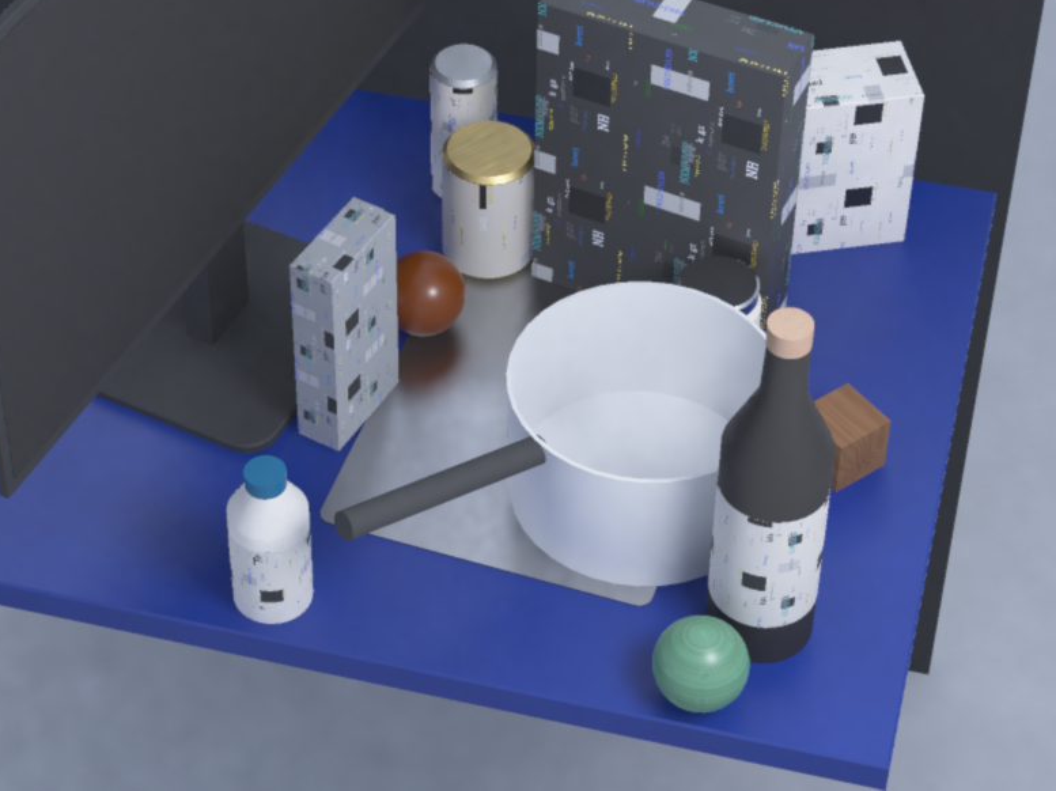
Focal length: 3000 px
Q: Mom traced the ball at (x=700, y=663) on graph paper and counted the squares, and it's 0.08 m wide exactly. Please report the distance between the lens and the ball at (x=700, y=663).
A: around 2.54 m
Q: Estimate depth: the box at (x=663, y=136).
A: around 2.77 m
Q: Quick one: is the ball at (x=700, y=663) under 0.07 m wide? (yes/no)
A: no
